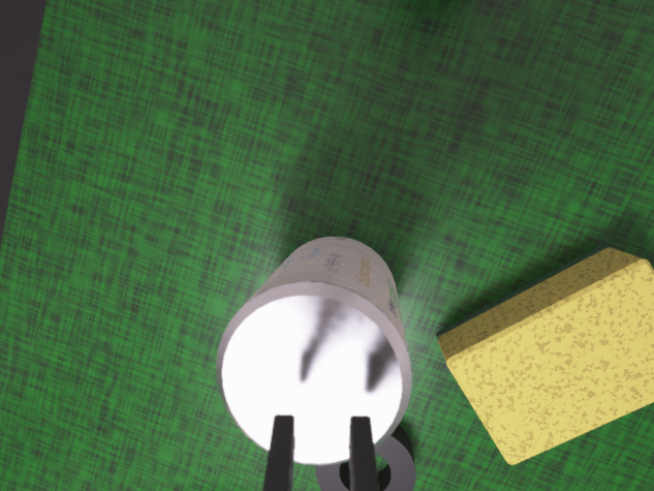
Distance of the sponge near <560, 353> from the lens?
214 millimetres
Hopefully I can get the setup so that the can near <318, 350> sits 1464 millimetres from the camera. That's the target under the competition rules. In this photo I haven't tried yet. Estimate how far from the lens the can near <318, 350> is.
152 millimetres
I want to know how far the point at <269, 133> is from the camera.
249 millimetres
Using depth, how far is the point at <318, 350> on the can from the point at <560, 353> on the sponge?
137 millimetres
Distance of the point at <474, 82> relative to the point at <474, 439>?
217 millimetres
